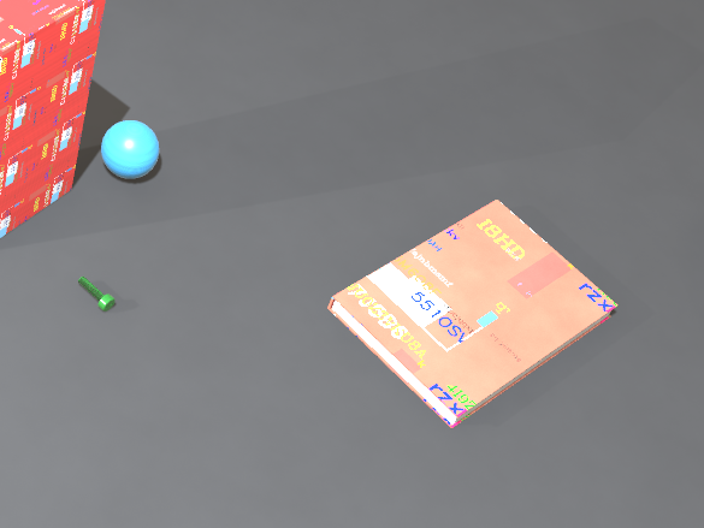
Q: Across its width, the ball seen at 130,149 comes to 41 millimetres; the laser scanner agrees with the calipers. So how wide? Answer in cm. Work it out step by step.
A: True size ≈ 4.1 cm (from the question)
No estimate is needed, so the answer is 4.1 cm.
